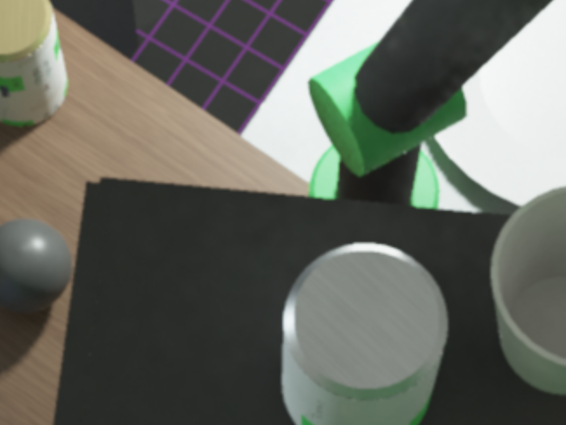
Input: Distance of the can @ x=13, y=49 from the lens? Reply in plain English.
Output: Approximately 1457mm.
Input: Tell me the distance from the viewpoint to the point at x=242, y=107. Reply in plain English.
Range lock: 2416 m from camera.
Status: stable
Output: Roughly 2416mm. The 2416 m figure must have the wrong number or unit.
